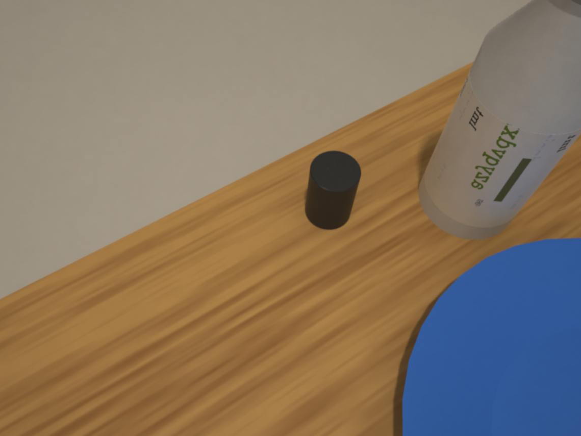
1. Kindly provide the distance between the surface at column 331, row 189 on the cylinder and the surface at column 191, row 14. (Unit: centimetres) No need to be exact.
23
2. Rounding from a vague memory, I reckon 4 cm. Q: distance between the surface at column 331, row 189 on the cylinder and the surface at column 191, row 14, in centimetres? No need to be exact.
23
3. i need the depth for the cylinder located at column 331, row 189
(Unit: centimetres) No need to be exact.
28
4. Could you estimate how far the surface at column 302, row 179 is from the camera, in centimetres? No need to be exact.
34
